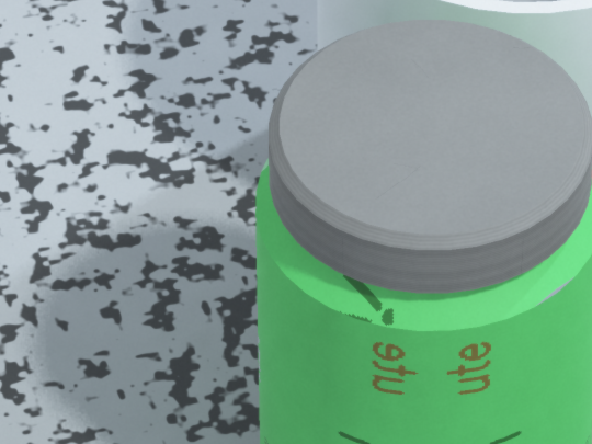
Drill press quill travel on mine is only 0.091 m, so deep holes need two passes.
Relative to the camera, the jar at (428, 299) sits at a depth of 0.867 m.
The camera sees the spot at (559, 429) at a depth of 0.903 m.
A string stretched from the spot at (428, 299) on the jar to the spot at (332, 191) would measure 0.026 m.
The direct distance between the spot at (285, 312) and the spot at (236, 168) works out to 0.121 m.
